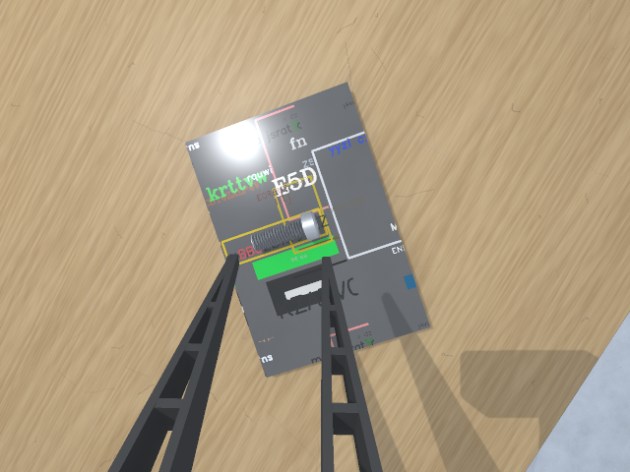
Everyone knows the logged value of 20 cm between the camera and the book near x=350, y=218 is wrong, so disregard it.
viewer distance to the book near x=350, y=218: 24 cm
